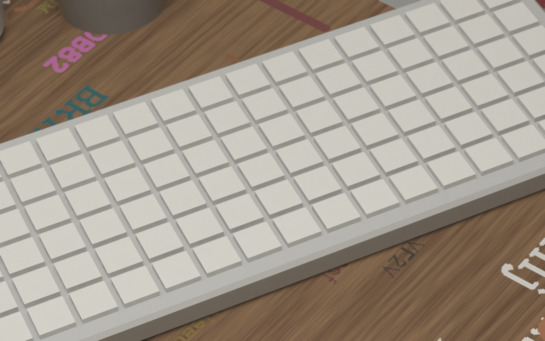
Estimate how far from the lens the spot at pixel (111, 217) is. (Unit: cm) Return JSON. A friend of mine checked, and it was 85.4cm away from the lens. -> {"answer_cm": 85.4}
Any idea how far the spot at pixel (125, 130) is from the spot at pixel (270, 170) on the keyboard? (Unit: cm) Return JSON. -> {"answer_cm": 7.3}
